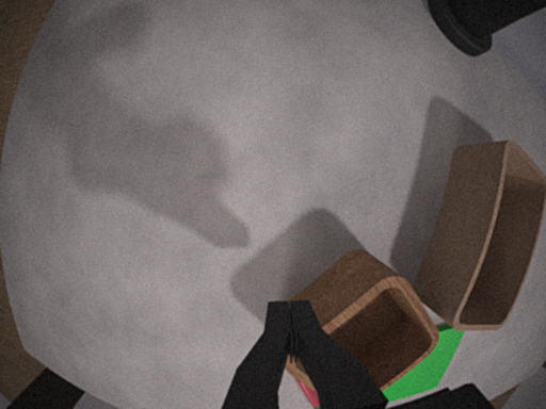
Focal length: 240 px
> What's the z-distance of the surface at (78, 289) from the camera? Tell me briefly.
About 6.8in.
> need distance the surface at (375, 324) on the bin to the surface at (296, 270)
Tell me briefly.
Around 3.7in, point to point.
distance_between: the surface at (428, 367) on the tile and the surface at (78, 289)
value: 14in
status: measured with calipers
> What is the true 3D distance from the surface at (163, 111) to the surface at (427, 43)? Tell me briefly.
9in
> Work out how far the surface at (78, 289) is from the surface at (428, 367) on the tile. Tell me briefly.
14in, as you mentioned.
